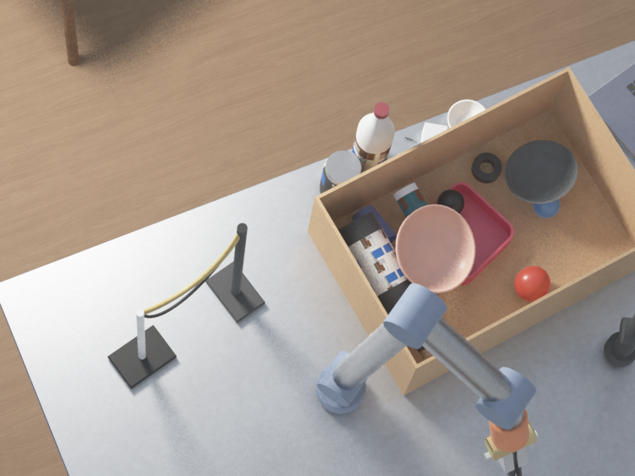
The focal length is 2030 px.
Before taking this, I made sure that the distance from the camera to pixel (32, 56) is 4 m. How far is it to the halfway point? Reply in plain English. That would be 2 m.
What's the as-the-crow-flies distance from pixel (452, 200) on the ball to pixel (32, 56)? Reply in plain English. It comes to 1.07 m.
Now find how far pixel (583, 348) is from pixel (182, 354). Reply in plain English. Straight line: 0.66 m.
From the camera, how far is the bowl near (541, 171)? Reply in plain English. Depth: 3.4 m.
